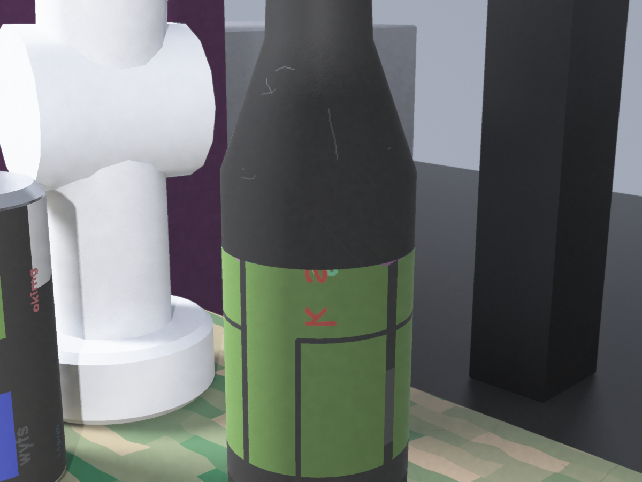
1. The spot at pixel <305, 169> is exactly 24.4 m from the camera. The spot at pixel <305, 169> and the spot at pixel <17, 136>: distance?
roughly 20.2 centimeters
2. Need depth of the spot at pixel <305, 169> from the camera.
That 24.4 m doesn't fit this picture. I'd estimate 24.4 centimeters.
